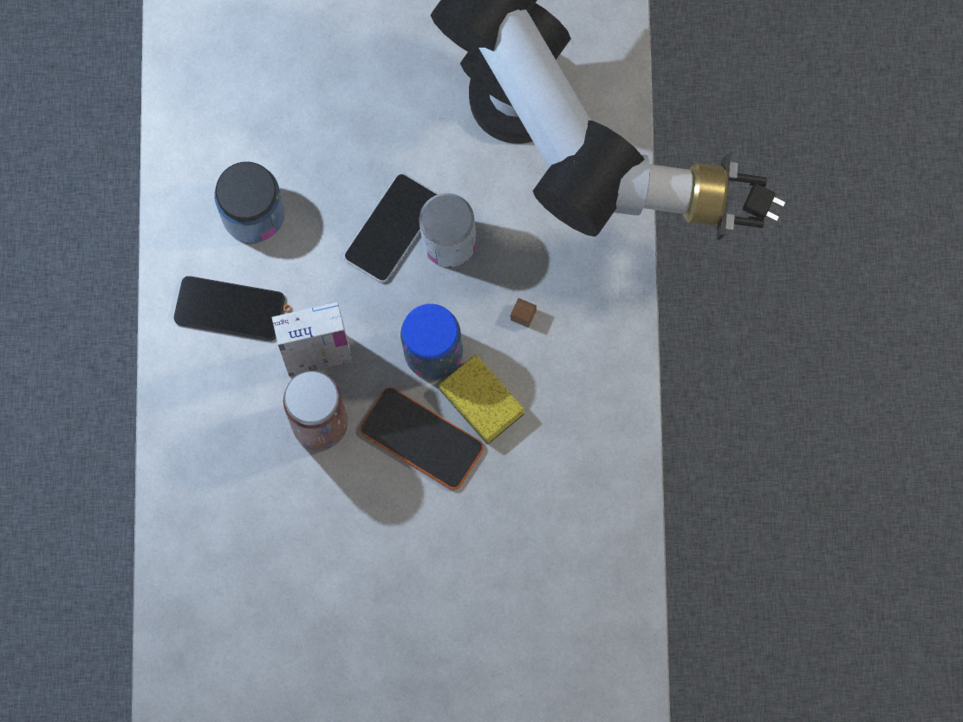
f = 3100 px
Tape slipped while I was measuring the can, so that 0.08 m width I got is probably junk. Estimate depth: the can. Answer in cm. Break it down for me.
Actual size: about 7.2 cm
Edges: (421, 232), (474, 227)
Apparent size = sqrt((474 - 421)^2 + (232 - 227)^2) = 53 px
Depth = focal length * actual size / apparent size = 3100 * 7.2 / 53 = 421.1 cm
